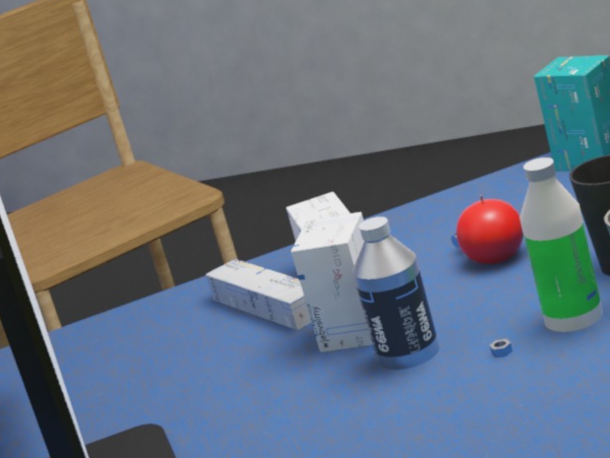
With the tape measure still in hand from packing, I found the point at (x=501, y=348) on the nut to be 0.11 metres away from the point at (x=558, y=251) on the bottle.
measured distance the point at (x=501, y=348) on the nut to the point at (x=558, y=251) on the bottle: 0.11 metres
